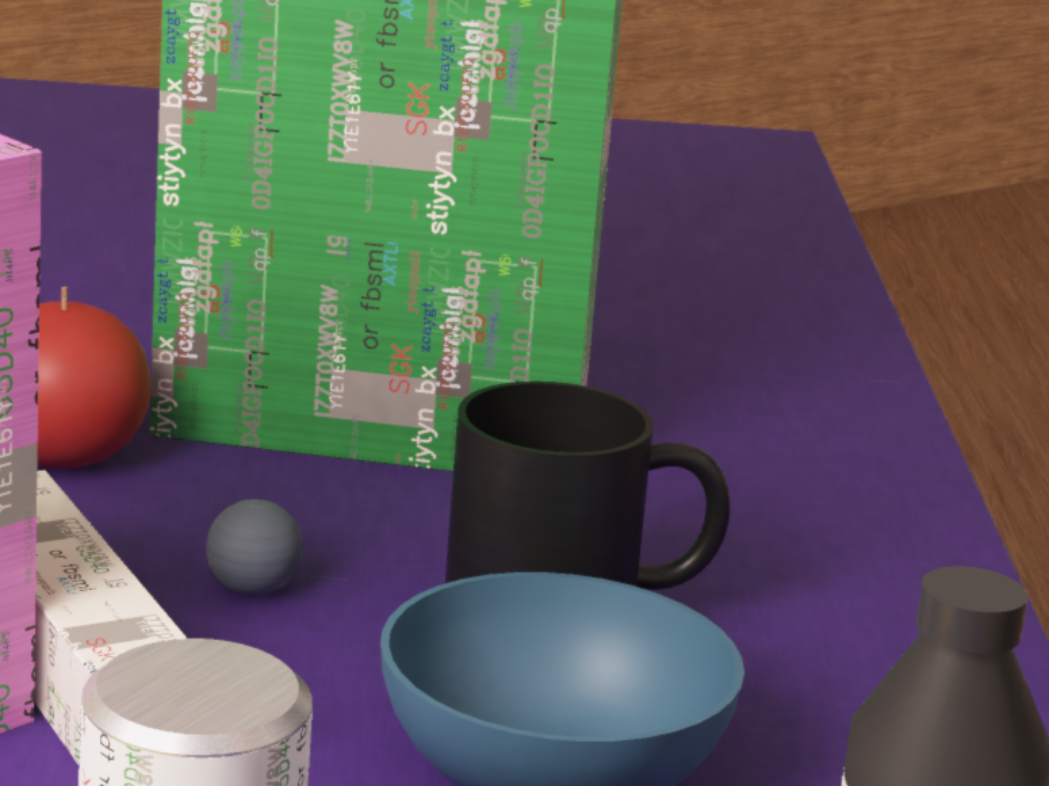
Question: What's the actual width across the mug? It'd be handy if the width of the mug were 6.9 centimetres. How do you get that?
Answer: Distance from the camera ≈ 103.5 cm
Edge pixels: (453, 480), (727, 489)
Size in the image = √((727 - 453)² + (489 - 480)²) = 274 px
Focal length ≈ 2590 px
Actual size = distance from the camera · size in the image / focal length = 103.5 · 274 / 2590 = 10.9 cm
